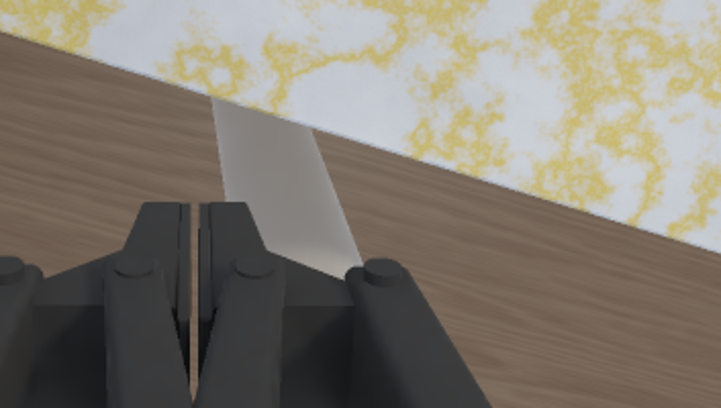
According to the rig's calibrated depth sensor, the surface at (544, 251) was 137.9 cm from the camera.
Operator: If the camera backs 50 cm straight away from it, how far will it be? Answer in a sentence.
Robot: That would be 187.9 cm.
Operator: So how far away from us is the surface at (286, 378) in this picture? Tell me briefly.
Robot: 11.4 cm.
